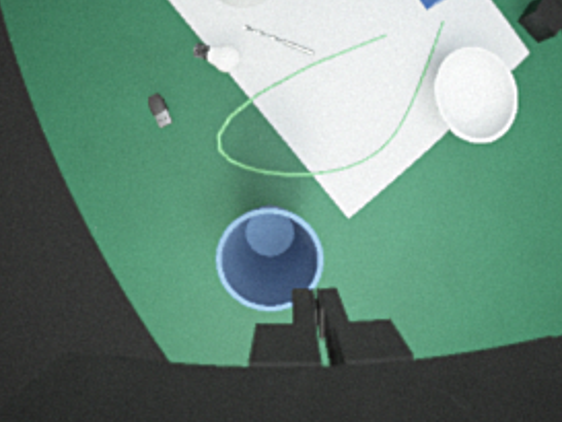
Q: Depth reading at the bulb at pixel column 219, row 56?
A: 0.31 m
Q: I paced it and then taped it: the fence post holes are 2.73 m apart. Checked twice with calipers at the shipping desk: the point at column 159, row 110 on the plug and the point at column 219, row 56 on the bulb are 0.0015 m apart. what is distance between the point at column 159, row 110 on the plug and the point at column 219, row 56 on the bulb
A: About 0.07 m, going by the photo. Is 0.0015 m a typo?
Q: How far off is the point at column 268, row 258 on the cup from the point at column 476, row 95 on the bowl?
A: 0.25 m
